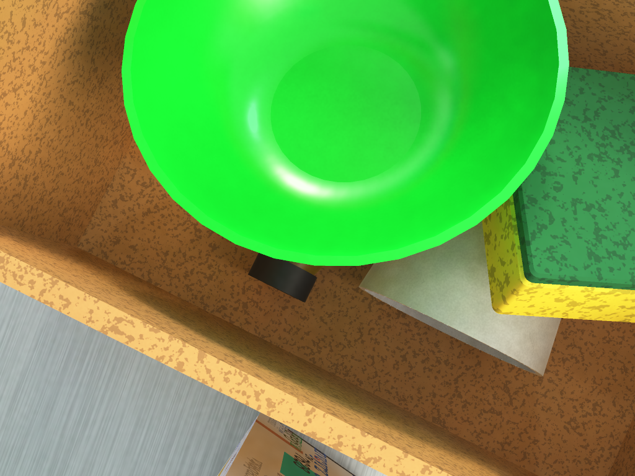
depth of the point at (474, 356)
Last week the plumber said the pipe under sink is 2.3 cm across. roughly 36.1 cm
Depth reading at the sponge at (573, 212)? roughly 23.5 cm
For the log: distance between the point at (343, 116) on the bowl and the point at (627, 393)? roughly 20.7 cm
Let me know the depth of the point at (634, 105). roughly 26.1 cm
